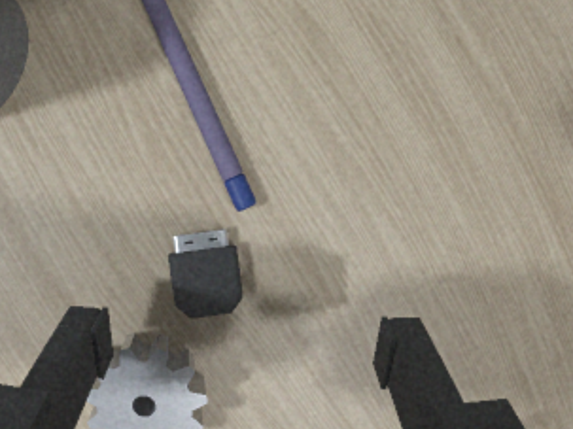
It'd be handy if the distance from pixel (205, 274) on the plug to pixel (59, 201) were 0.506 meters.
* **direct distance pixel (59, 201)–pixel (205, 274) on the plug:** 0.071 meters
